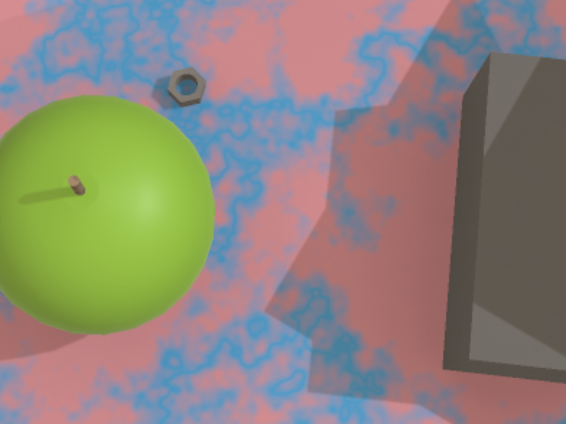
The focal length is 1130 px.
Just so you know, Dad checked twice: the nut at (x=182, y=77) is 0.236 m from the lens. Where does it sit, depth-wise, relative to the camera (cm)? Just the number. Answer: 23.6
